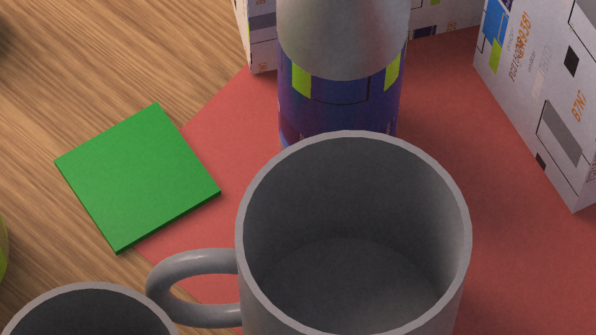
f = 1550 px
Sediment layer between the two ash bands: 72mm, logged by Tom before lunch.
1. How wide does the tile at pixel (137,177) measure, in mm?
54
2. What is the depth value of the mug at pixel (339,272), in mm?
657
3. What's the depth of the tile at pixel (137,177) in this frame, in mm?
680
